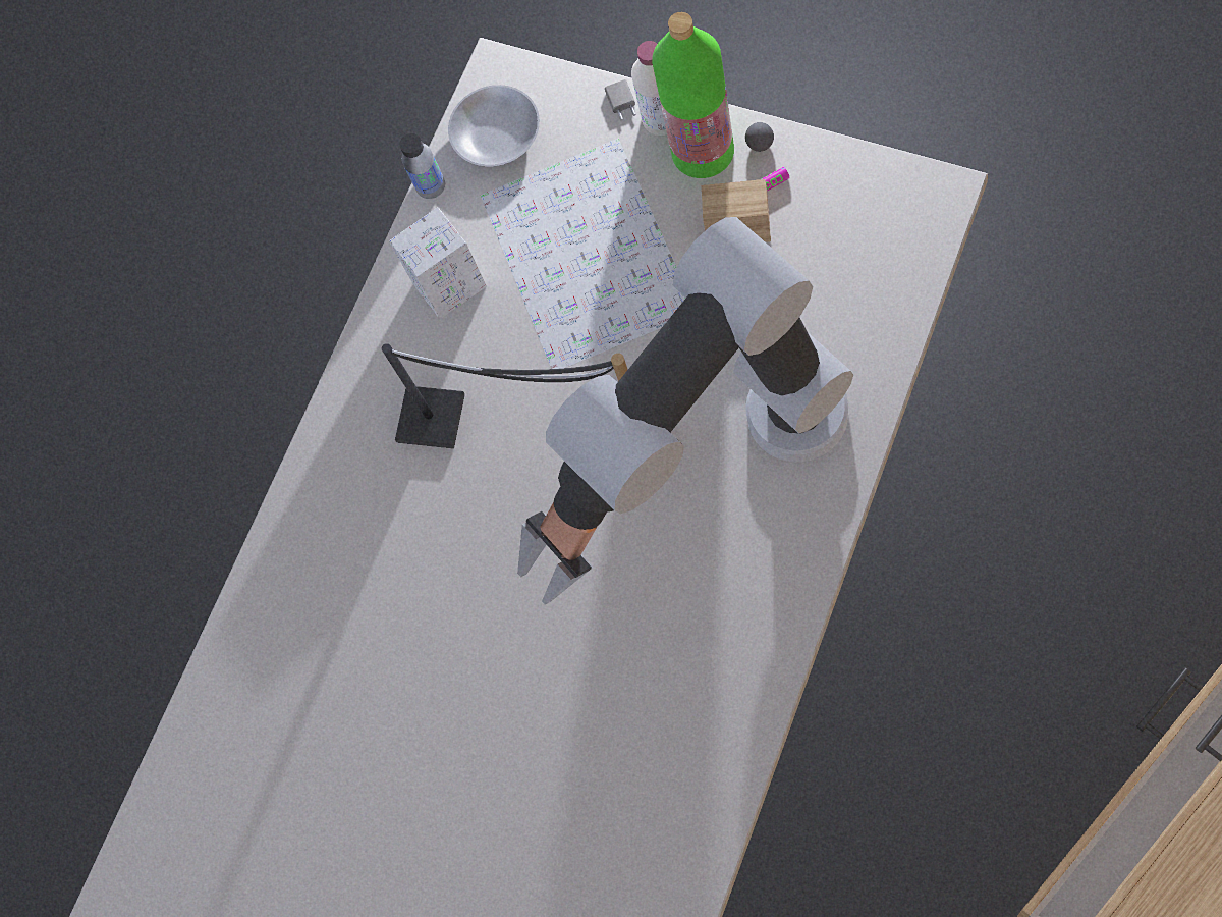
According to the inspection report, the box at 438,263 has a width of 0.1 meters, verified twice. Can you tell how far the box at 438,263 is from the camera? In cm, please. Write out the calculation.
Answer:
True size = 10.0 cm (your figure)
Edges: (411, 282), (466, 244)
Apparent size = sqrt((466 - 411)^2 + (282 - 244)^2) = 67 px
Focal length ≈ 1760 px
Depth = focal length * true size / apparent size = 1760 * 10.0 / 67 = 262.7 cm
